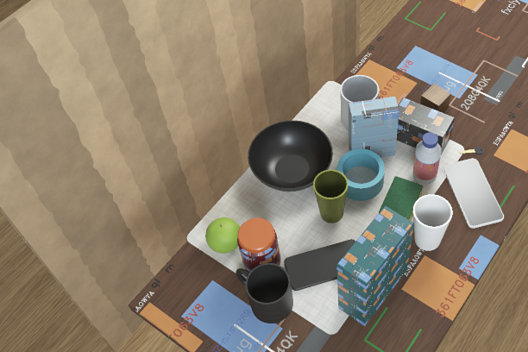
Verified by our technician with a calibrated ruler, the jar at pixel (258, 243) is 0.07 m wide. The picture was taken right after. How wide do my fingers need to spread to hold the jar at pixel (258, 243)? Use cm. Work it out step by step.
Actual size: about 7.0 cm, as given
Answer: 7.0 cm
